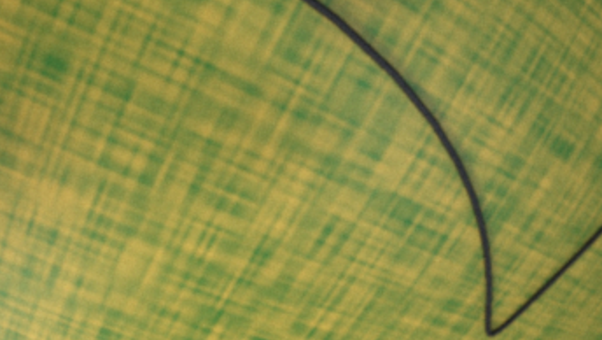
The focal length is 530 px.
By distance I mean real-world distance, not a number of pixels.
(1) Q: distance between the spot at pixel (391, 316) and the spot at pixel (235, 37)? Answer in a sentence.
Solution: It's about 13.2 cm.
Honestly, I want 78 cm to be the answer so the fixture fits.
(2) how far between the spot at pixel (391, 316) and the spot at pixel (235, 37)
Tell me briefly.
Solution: About 13.2 cm apart.
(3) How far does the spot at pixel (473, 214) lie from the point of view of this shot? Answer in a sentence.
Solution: It's roughly 20.3 cm from the lens.
